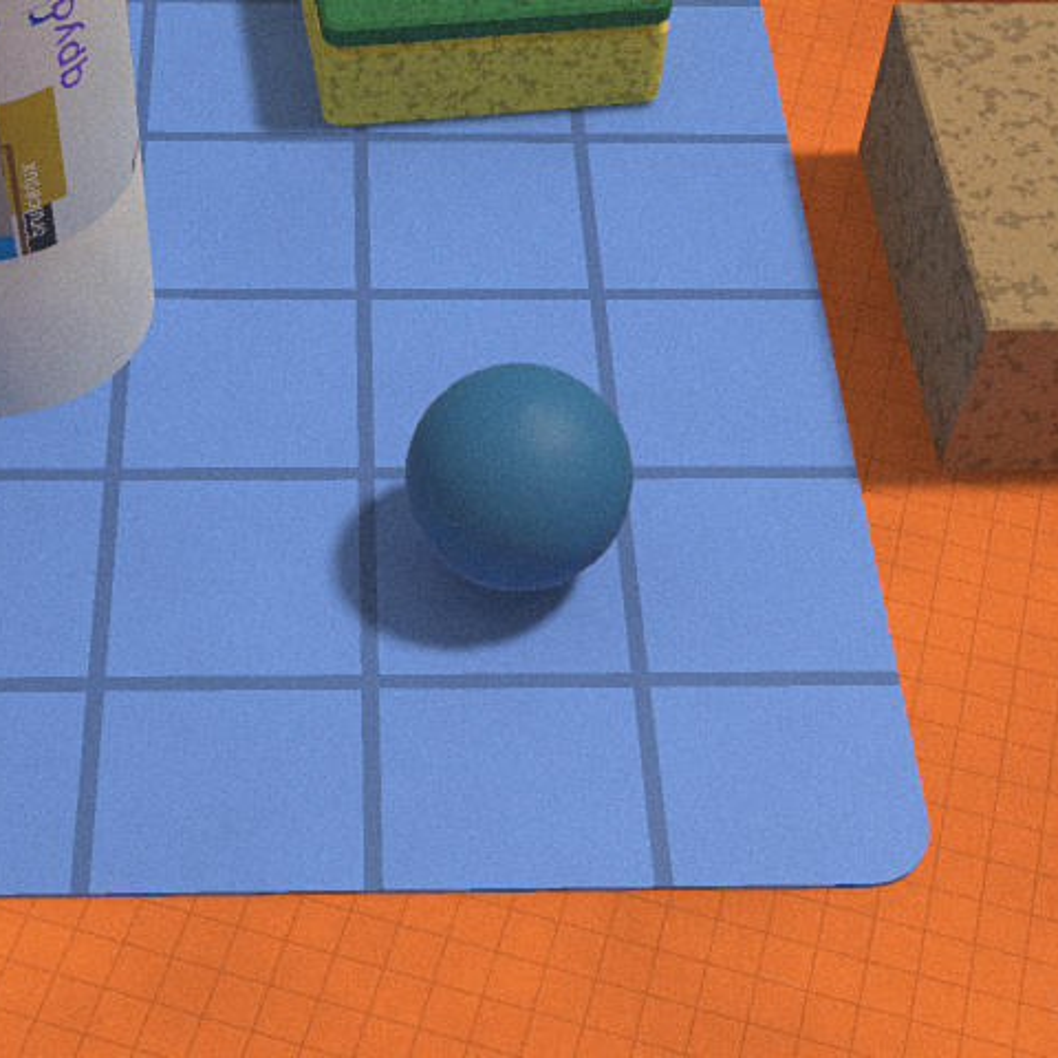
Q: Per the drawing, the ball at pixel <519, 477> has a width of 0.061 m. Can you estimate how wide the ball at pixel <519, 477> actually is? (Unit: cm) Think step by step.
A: Real size = 6.1 cm (your figure)
Answer: 6.1 cm
